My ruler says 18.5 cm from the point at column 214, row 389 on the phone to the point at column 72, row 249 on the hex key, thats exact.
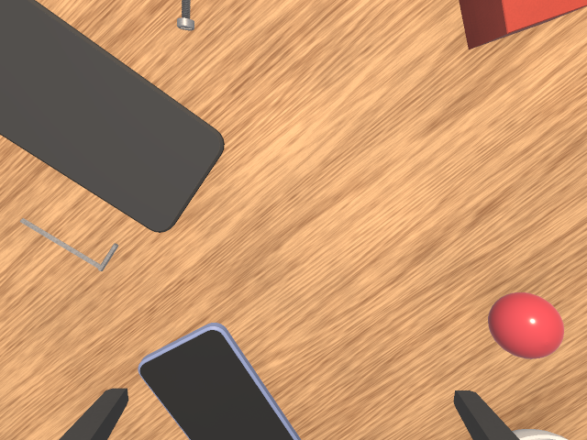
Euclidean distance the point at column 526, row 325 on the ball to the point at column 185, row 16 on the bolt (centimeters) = 36.5
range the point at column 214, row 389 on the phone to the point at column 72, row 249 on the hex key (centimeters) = 18.5
